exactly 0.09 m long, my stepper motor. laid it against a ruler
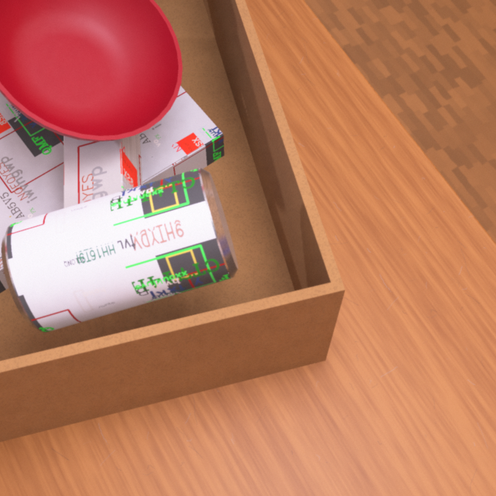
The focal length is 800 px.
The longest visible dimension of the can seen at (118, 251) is 0.123 m.
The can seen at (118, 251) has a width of 0.064 m.
